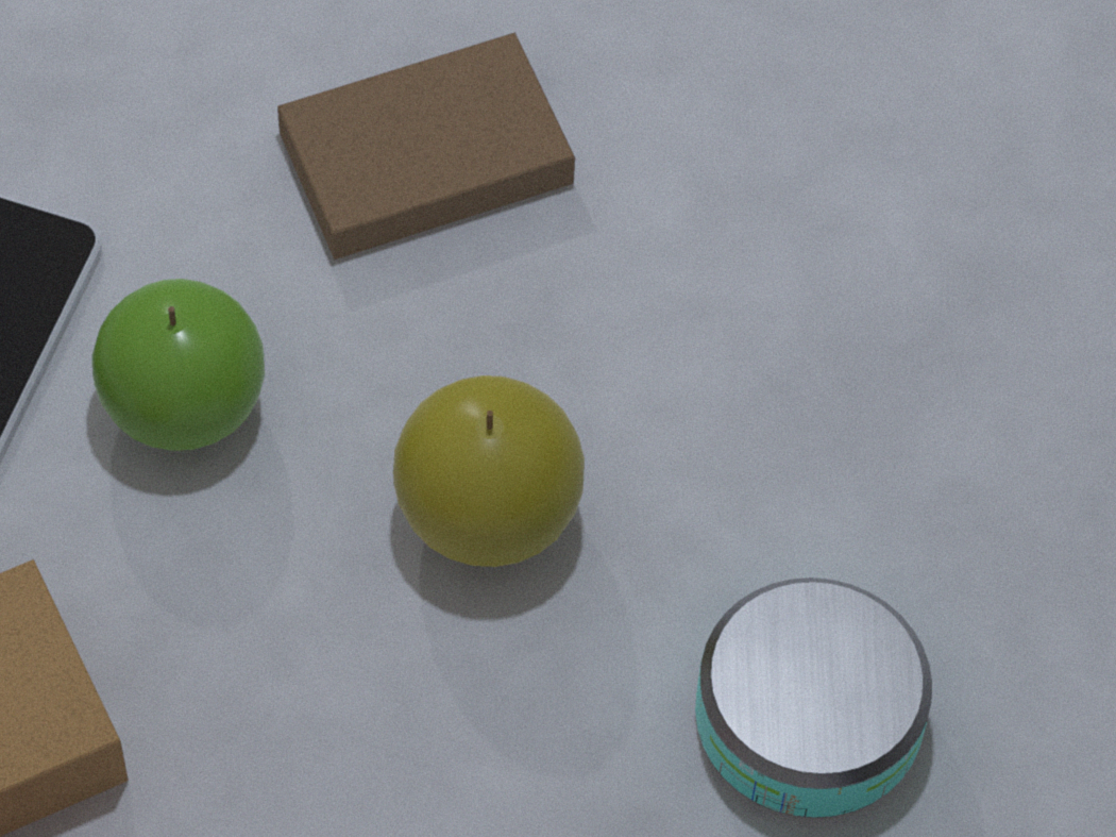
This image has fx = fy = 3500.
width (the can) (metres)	0.08
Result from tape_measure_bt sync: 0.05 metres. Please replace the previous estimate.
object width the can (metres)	0.05
